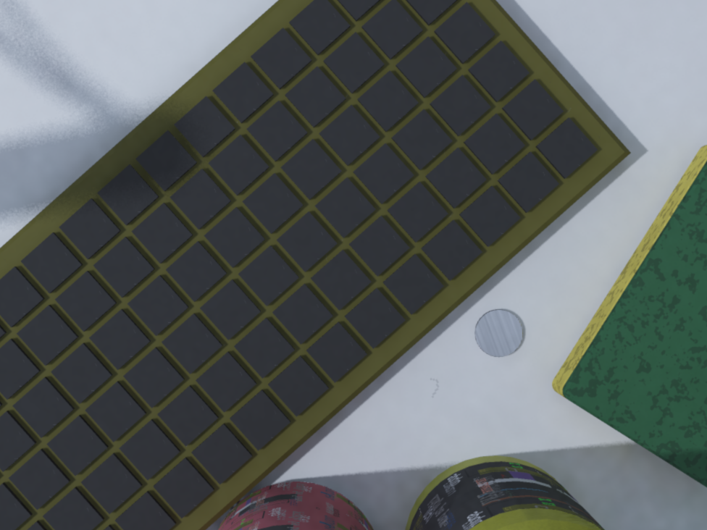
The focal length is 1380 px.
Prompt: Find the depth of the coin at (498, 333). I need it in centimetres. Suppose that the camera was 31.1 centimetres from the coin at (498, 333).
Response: 31.1 centimetres.

